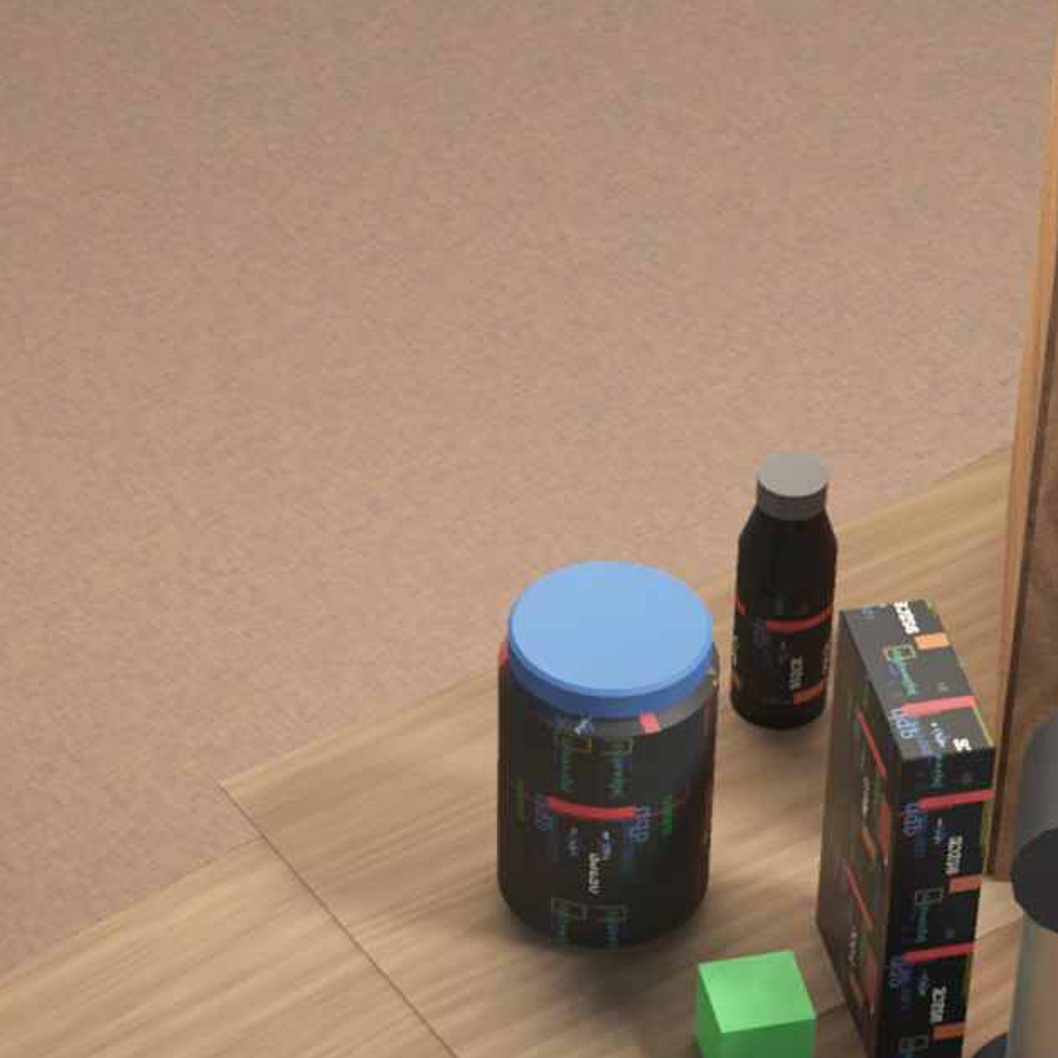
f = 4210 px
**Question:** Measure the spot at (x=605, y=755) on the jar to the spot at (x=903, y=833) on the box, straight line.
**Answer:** Close to 13 cm.

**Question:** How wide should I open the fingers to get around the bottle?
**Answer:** Around 4 cm, I'd say.

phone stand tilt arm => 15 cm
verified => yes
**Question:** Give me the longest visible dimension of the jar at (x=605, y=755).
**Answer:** around 16 cm

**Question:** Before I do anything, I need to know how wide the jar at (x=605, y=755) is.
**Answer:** Maybe 9 cm.

